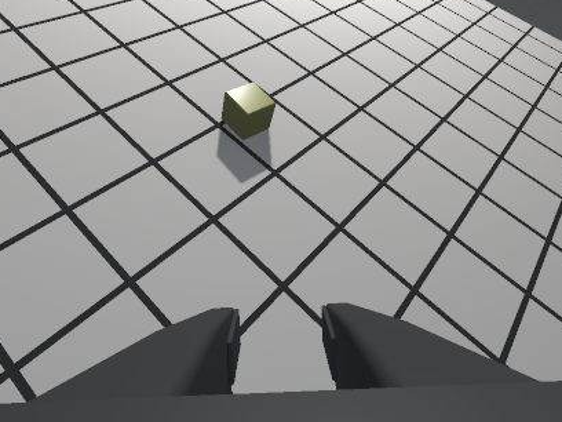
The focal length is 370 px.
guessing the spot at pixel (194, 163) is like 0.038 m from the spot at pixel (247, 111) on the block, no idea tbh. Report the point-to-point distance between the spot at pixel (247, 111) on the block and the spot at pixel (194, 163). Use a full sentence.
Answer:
As the crow flies, the spot at pixel (247, 111) on the block to the spot at pixel (194, 163) is 0.041 m.
